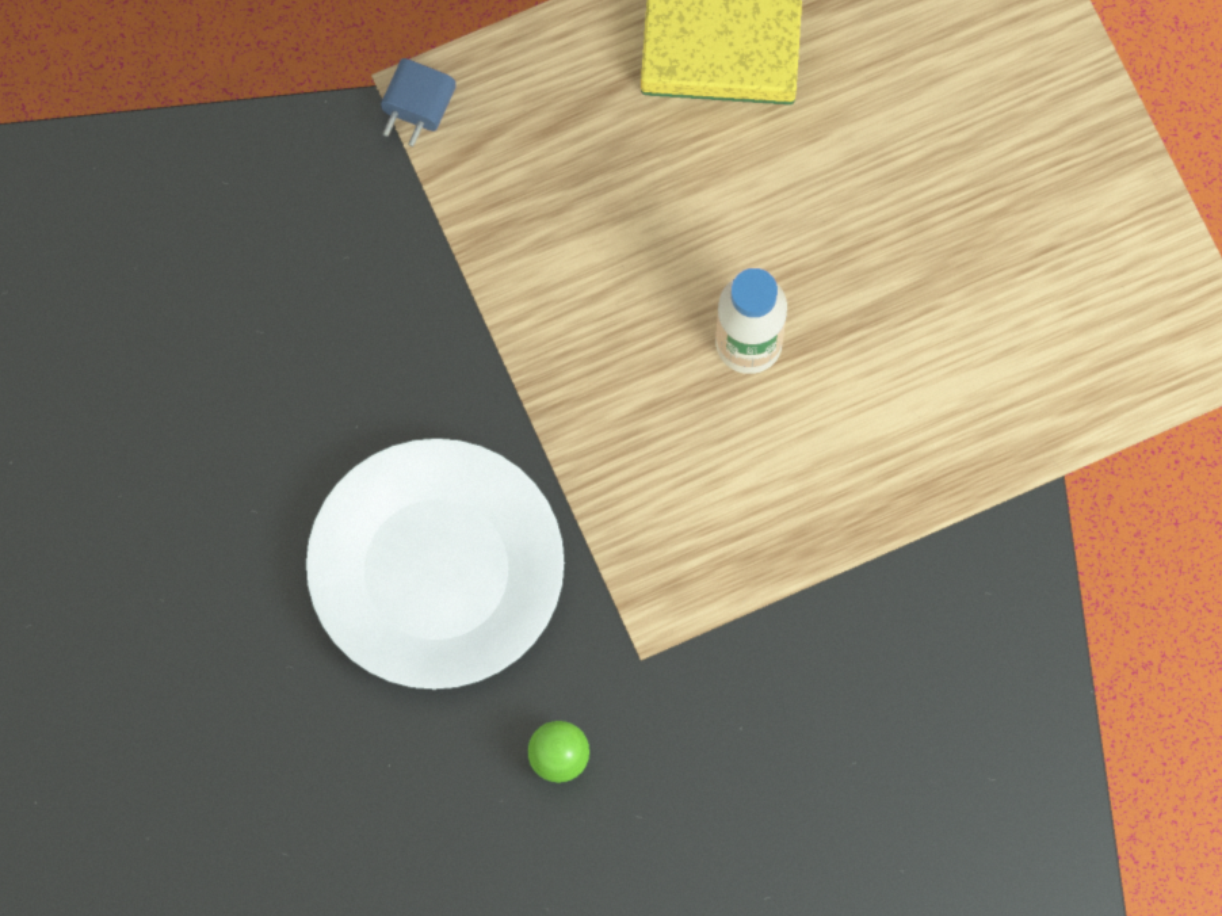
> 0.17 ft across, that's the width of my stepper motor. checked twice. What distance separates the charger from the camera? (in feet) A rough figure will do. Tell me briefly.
Looks like 10 ft.
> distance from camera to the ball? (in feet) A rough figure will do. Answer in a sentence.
The ball sits about 10 ft away.
